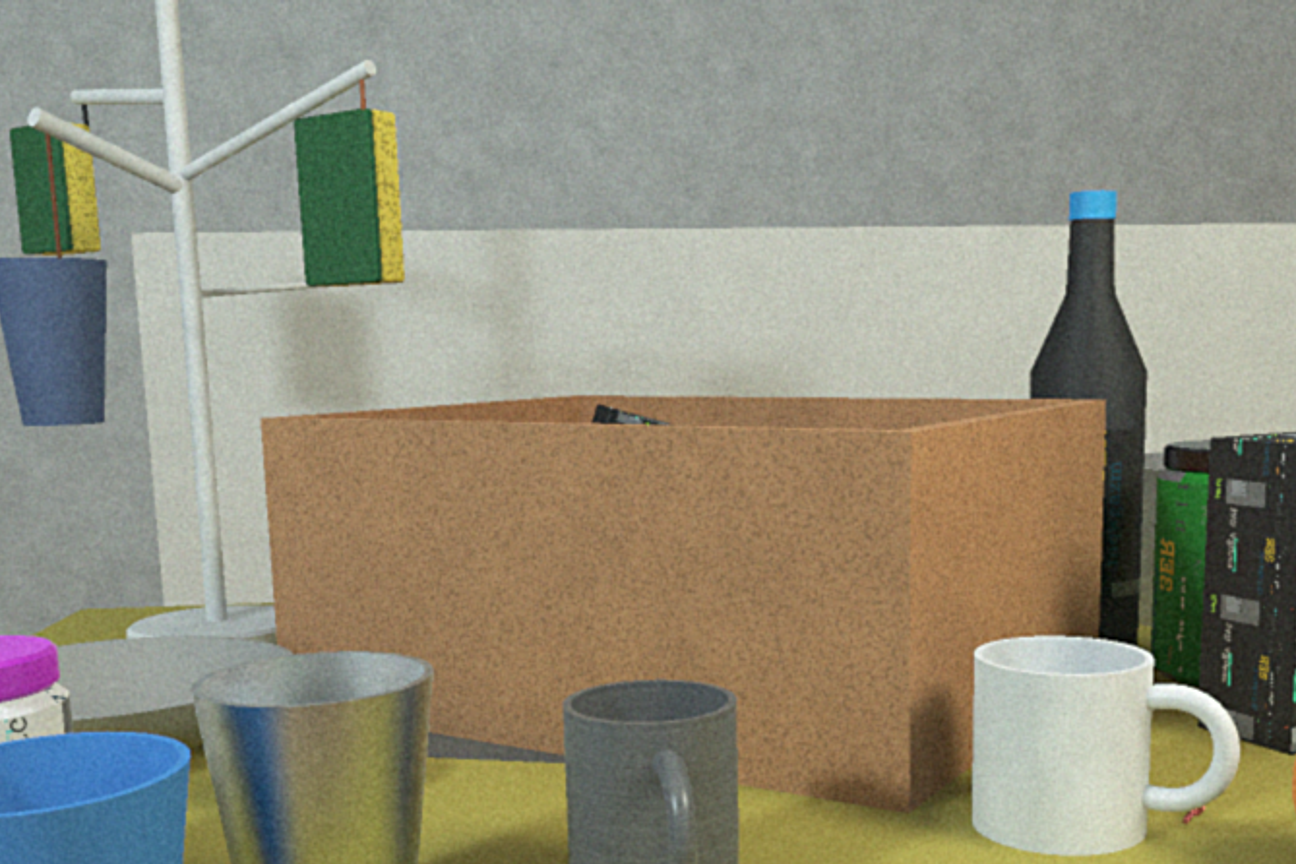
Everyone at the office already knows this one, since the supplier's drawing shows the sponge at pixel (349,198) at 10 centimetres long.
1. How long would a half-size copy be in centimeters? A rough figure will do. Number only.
5
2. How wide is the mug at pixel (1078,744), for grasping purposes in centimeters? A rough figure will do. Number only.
10
